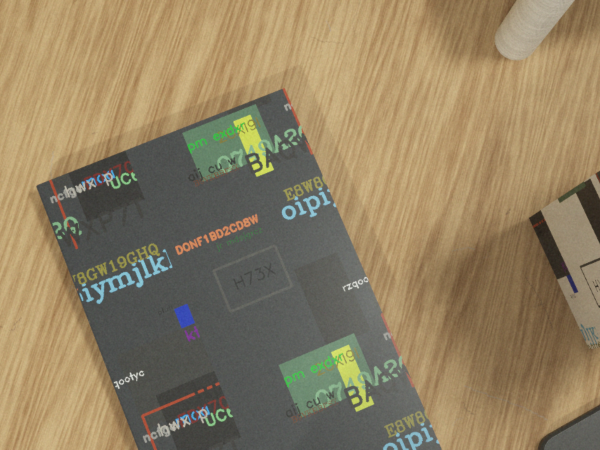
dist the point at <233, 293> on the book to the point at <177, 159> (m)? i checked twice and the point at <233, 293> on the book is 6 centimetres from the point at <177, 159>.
0.06
